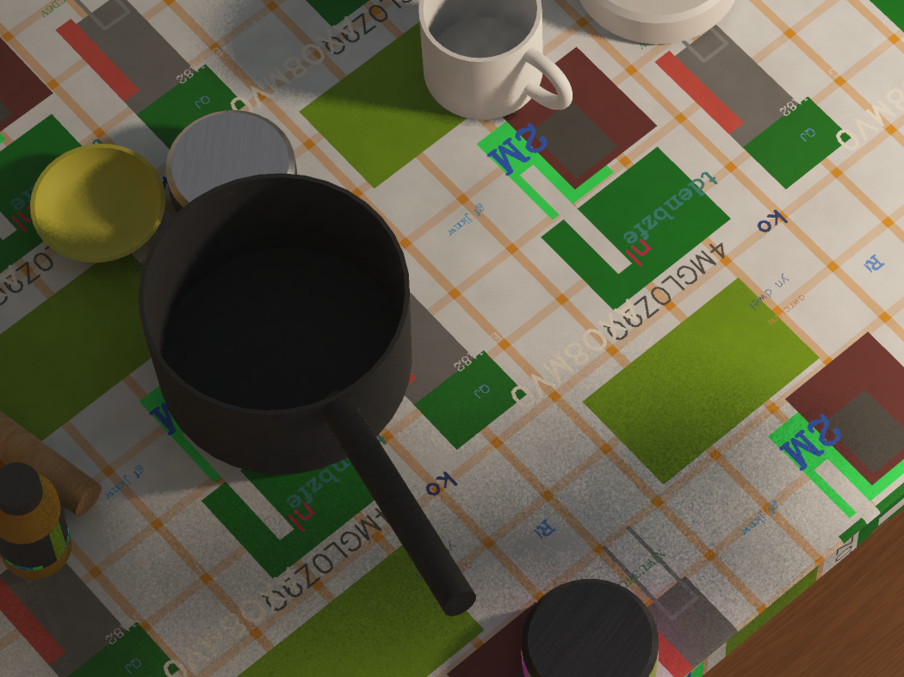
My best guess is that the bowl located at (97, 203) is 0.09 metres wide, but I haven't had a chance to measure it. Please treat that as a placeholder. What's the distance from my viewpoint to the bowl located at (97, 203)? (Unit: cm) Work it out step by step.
Physical span ≈ 8.8 cm
Opposite edges: (30, 203), (164, 203)
Span in pixels = 164 − 30 = 134 px
Focal length ≈ 3900 px
Distance = focal length × physical span ÷ span in pixels = 3900 × 8.8 ÷ 134 = 256.1 cm
